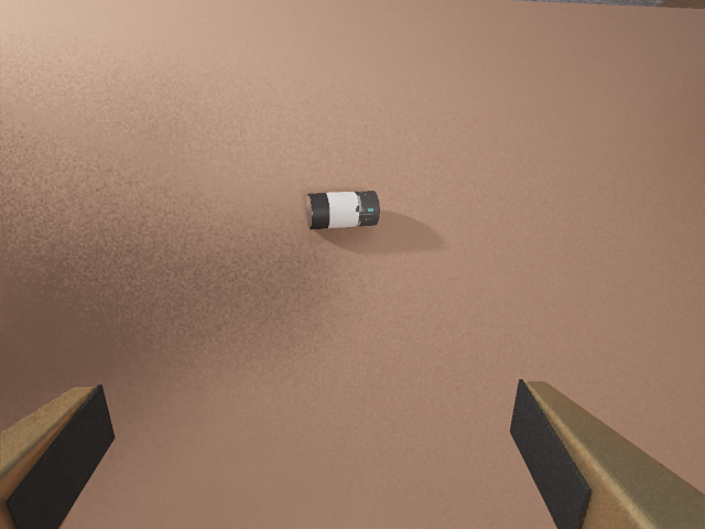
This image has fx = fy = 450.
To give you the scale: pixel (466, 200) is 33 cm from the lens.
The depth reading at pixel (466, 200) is 33 cm.
